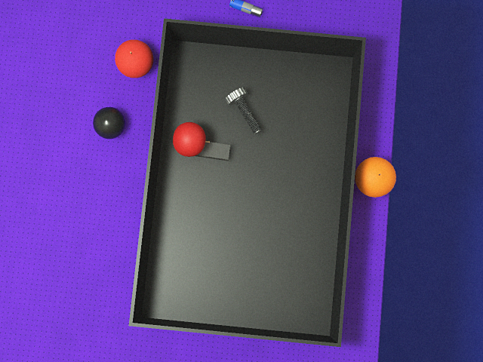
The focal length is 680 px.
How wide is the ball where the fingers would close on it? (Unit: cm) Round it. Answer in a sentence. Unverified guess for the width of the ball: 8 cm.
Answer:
I'd say 7 cm.
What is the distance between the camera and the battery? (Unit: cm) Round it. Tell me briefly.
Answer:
Approximately 145 cm.
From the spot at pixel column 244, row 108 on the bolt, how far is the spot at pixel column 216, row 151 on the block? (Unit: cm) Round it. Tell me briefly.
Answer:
~11 cm
